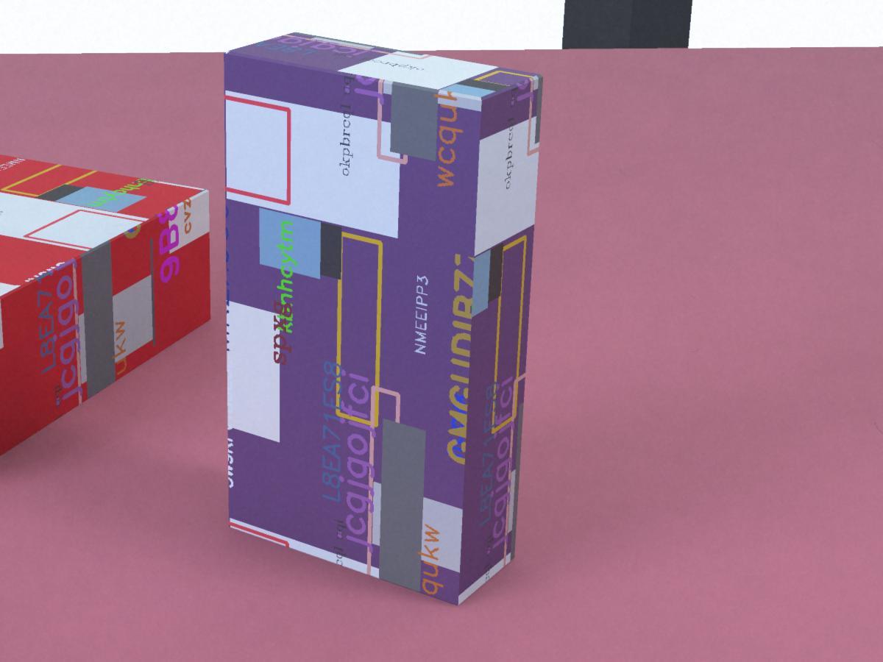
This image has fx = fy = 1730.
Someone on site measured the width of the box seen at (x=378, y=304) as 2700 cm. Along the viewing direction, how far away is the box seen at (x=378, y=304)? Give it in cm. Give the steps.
2700 cm can't be right, so I'll go by the picture.
Real span ≈ 10.0 cm
Opposite edges: (227, 309), (527, 327)
Apparent span = sqrt((527 - 227)^2 + (327 - 309)^2) = 301 px
Depth = focal length * real span / apparent span = 1730 * 10.0 / 301 = 57.5 cm
